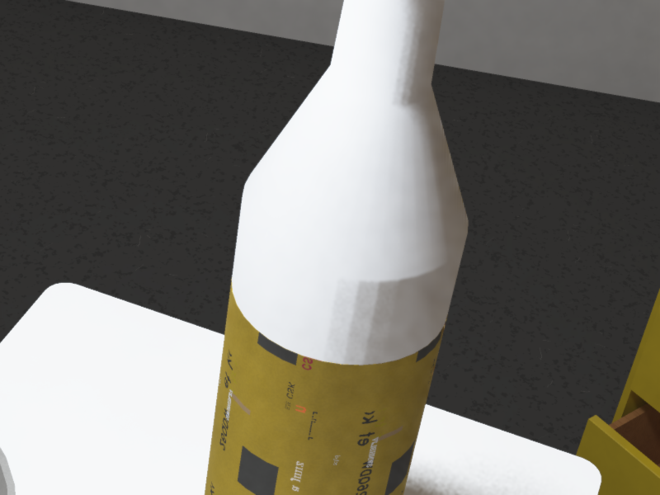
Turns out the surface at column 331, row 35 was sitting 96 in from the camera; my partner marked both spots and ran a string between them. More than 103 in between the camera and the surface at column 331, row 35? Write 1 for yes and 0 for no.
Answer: 0
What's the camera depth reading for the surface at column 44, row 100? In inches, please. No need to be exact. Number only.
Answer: 87
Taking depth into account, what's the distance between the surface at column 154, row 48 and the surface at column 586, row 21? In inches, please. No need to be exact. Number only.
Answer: 27
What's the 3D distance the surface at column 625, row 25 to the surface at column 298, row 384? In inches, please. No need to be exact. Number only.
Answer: 80
